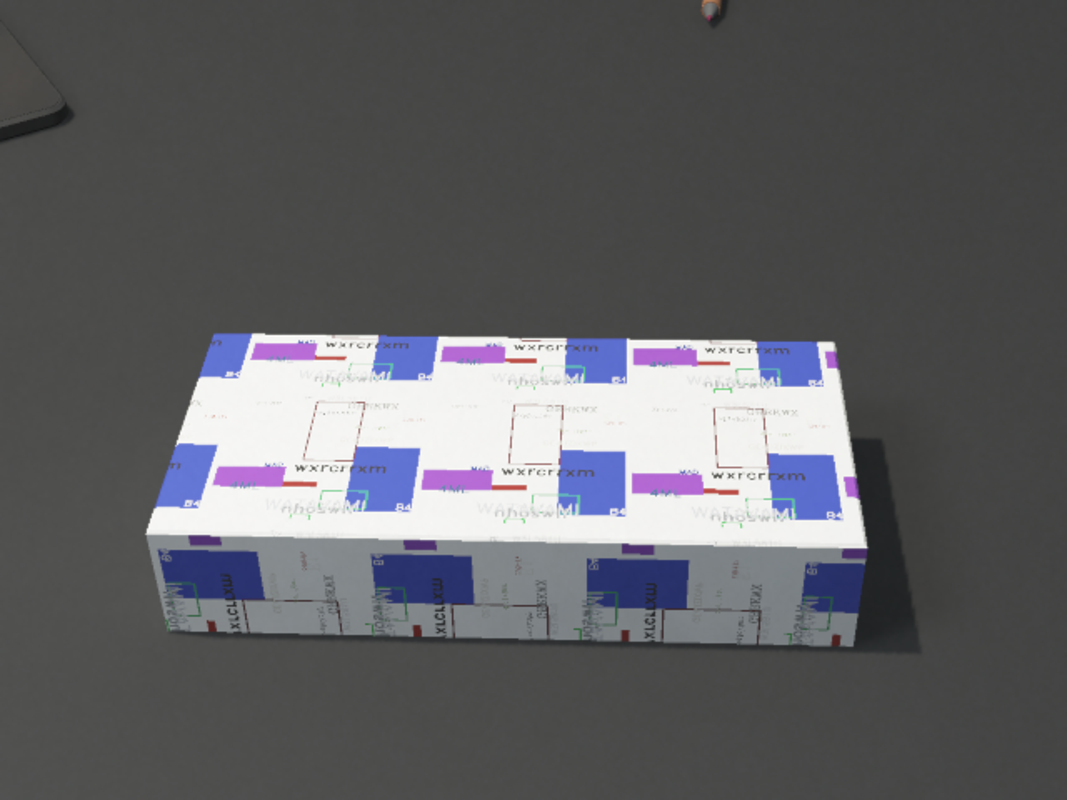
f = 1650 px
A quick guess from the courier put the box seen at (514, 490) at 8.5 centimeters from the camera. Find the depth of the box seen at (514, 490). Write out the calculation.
Real span ≈ 17.7 cm
Edge pixels: (164, 484), (858, 494)
Apparent span = sqrt((858 - 164)^2 + (494 - 484)^2) = 694 px
Depth = focal length * real span / apparent span = 1650 * 17.7 / 694 = 42.1 cm
